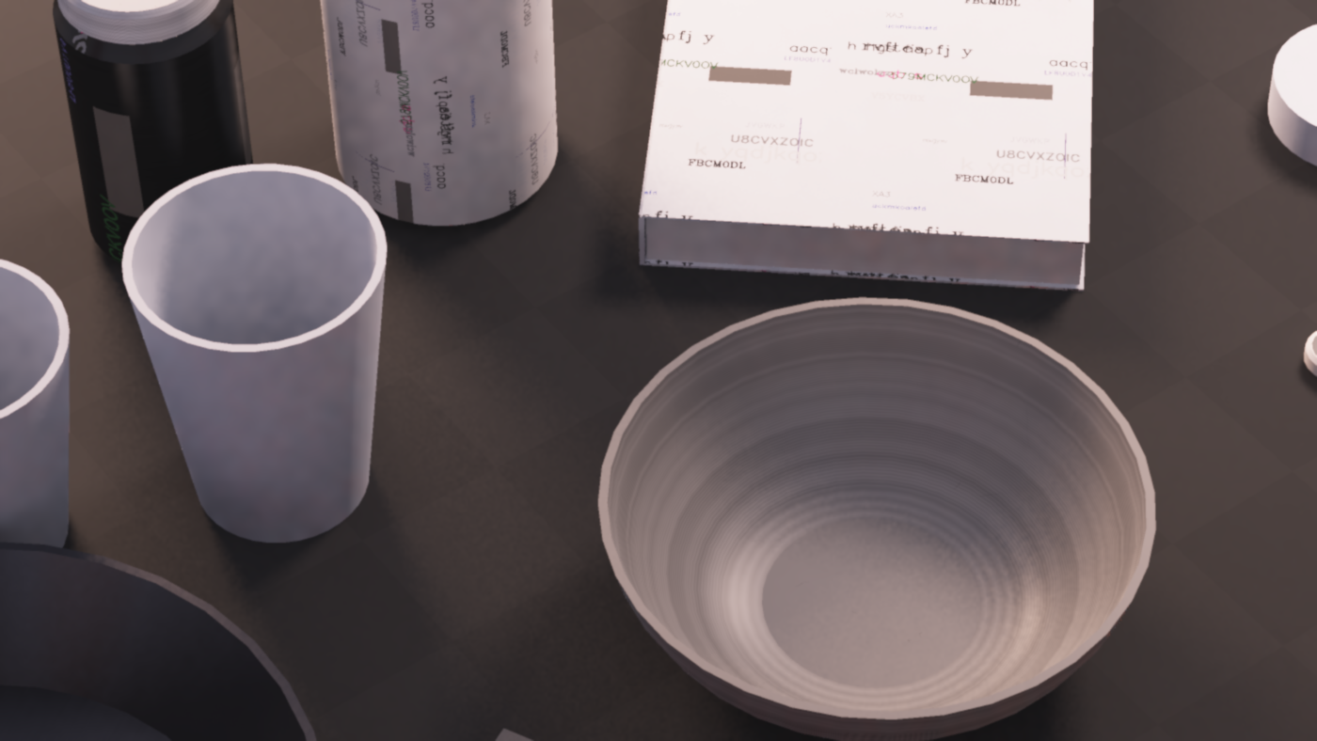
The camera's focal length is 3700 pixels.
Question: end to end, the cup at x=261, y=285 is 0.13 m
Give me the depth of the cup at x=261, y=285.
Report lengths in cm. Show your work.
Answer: True size = 13.0 cm, as given
Edge pixels: (233, 533), (261, 164)
Apparent size = √((261 − 233)² + (533 − 164)²) = 370 px
Depth = focal length × true size ÷ apparent size = 3700 × 13.0 ÷ 370 = 130.0 cm
